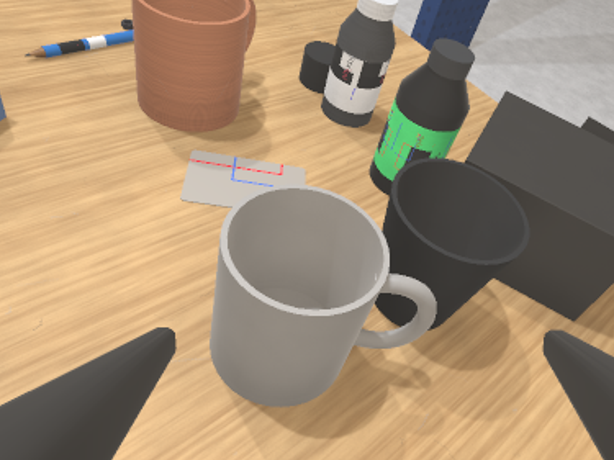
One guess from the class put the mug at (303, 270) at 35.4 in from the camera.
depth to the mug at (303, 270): 12.2 in
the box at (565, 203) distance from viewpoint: 12.3 in
